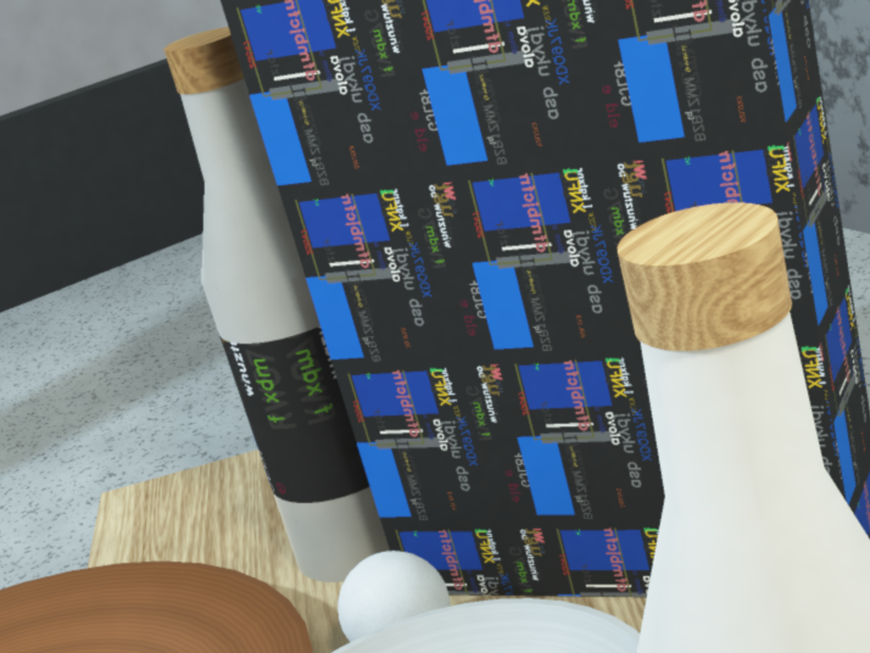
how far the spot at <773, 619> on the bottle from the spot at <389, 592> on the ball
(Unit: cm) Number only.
30.8
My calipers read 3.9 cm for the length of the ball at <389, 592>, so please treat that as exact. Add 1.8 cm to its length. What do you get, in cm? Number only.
5.7
